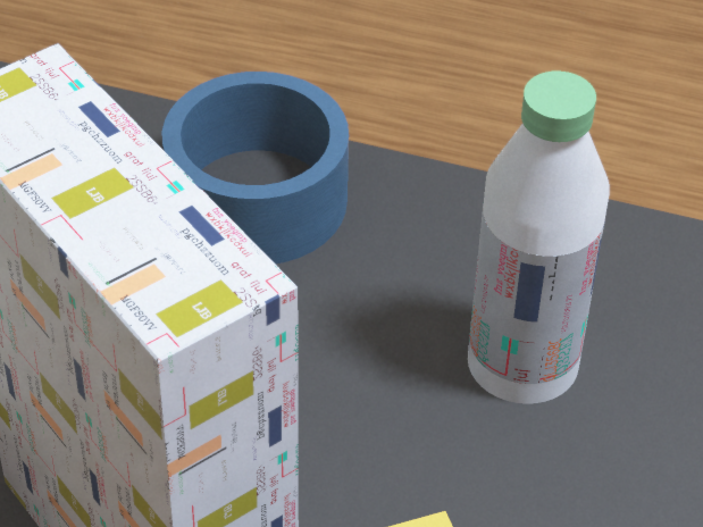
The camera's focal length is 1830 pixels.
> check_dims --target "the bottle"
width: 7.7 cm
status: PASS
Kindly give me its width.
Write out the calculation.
Actual span ≈ 7.7 cm, as given
There's nothing to calculate: the width is 7.7 cm.
